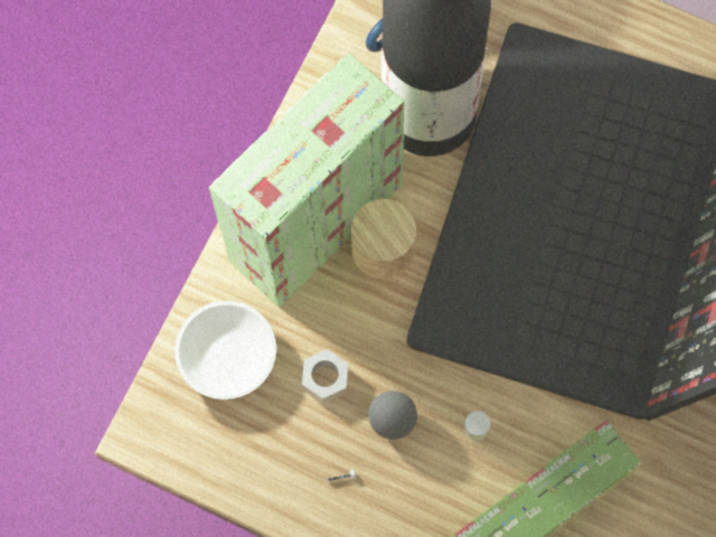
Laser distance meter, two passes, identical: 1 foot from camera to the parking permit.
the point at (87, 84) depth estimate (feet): 8
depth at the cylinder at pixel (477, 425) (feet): 5
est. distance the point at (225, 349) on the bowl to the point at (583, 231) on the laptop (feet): 1
